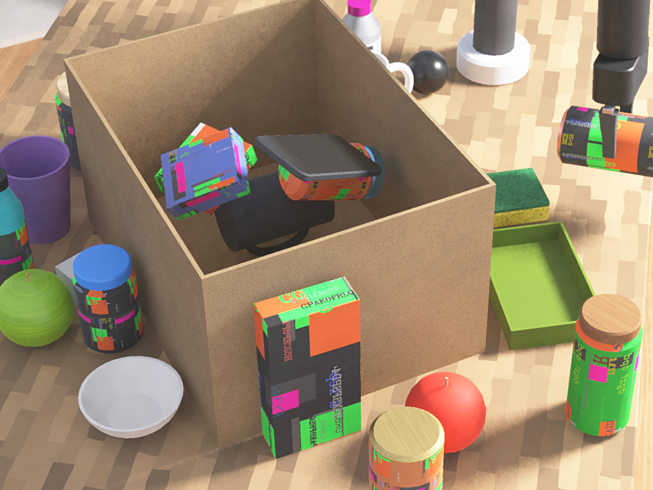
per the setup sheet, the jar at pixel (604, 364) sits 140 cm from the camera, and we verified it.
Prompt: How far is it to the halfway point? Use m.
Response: 0.7

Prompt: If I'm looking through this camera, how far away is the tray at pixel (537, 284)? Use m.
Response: 1.64

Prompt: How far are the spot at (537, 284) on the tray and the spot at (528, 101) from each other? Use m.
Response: 0.36

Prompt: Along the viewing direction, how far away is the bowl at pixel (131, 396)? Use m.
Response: 1.52

